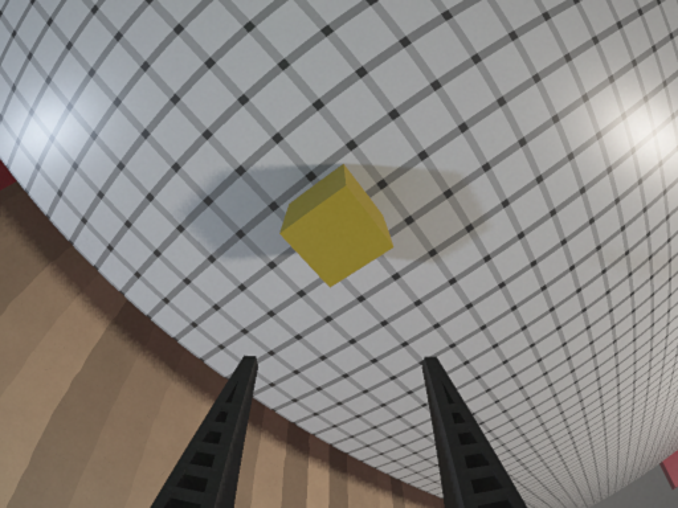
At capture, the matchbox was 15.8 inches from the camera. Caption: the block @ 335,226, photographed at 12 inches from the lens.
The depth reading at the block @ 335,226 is 12 inches.
